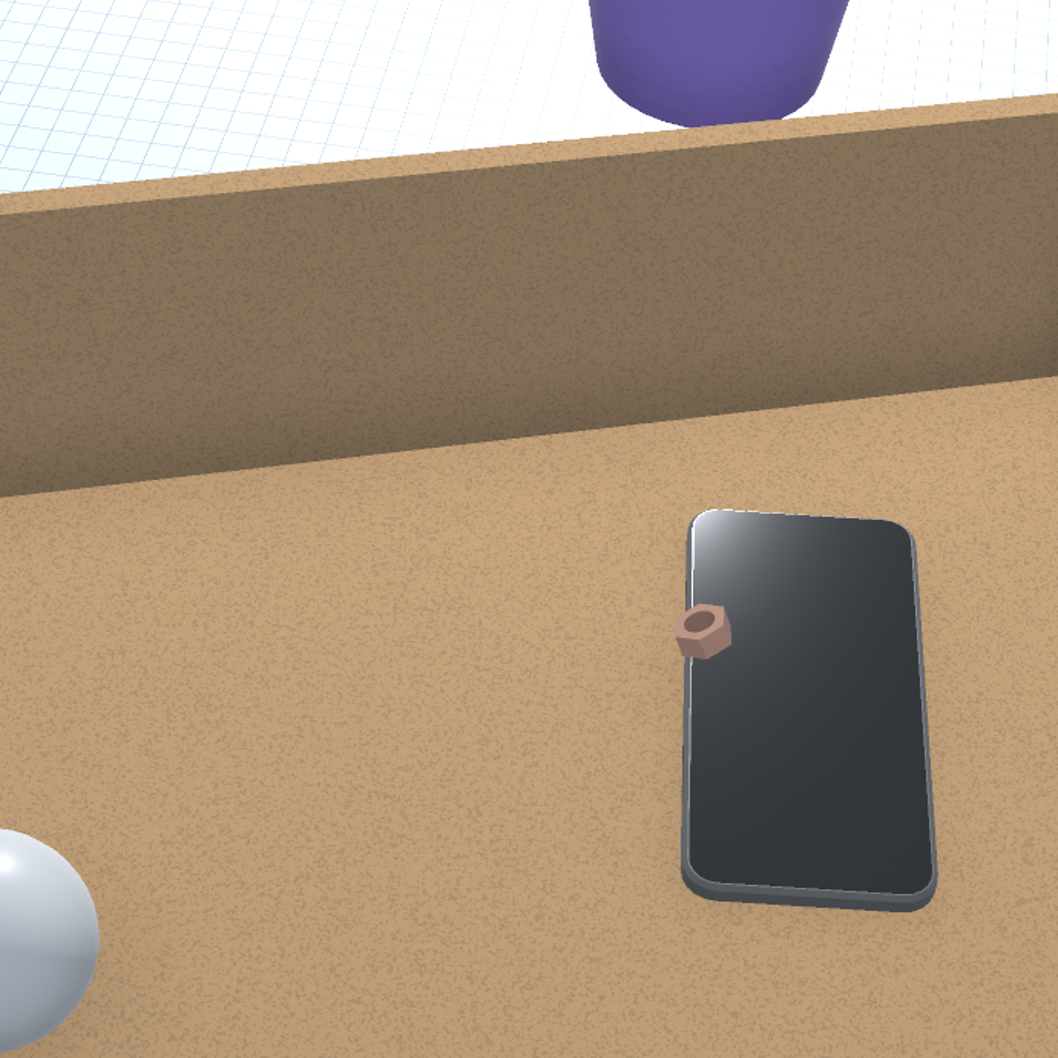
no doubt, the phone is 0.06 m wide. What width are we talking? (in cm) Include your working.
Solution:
True span = 6.0 cm, as given
There's nothing to calculate: the width is 6.0 cm.
